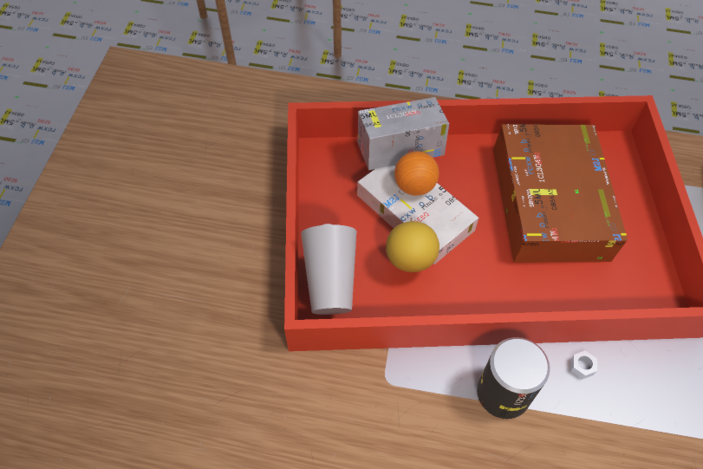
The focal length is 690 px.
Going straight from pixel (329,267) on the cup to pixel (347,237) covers 5cm.
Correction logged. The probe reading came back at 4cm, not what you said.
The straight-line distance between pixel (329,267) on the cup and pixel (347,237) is 4cm.
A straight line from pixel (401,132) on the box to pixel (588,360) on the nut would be 34cm long.
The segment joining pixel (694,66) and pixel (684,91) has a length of 11cm.
